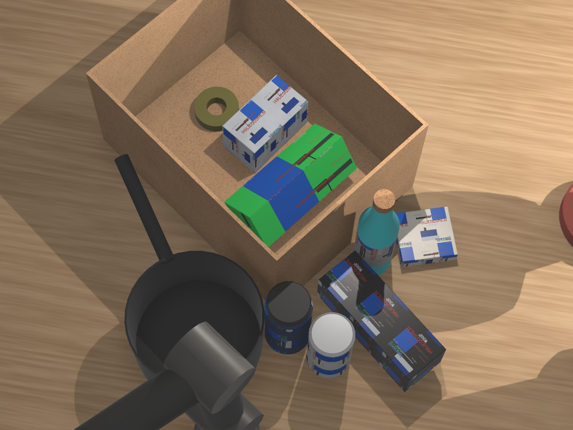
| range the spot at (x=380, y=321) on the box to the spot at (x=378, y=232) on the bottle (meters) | 0.14 |
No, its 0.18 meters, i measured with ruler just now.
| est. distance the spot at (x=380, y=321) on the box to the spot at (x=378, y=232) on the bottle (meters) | 0.18 |
